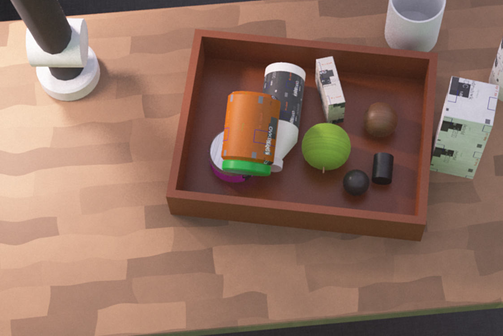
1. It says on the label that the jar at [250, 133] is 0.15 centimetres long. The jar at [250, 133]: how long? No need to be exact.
It looks closer to 13 centimetres, so I'd double-check that 0.15 centimetres.
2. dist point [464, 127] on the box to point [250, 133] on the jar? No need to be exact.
32 centimetres
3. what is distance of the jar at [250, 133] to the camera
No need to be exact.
170 centimetres
